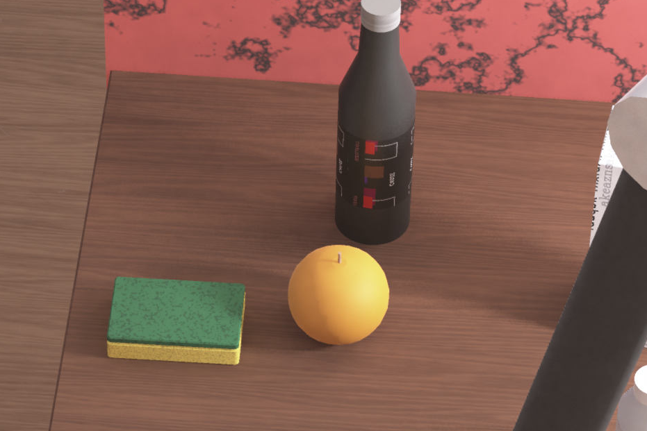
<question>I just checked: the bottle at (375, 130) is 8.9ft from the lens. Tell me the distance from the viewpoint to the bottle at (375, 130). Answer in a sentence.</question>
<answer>The answer is 8.9ft.</answer>
